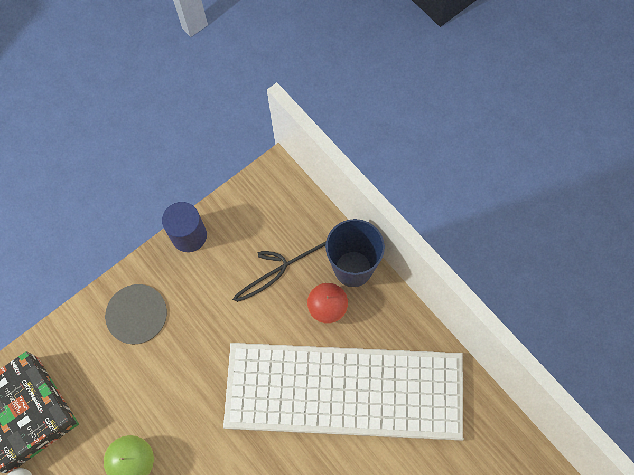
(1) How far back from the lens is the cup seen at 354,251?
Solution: 49.9 inches
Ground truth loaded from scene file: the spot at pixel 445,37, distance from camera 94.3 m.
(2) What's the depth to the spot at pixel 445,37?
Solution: 94.3 m can't be right. It looks like about 94.3 inches.
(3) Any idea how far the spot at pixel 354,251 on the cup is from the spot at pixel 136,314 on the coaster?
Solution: 14.3 inches
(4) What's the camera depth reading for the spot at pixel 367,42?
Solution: 94.3 inches
